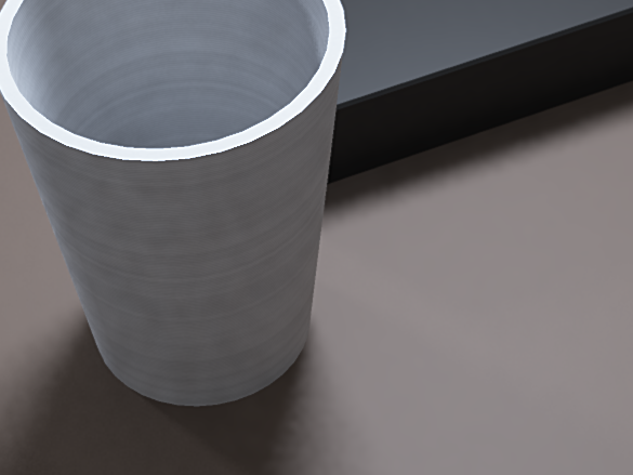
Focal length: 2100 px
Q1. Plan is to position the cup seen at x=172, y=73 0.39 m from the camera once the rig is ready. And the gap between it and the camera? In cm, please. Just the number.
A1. 43.6

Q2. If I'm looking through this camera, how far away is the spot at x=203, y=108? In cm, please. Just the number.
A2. 44.2

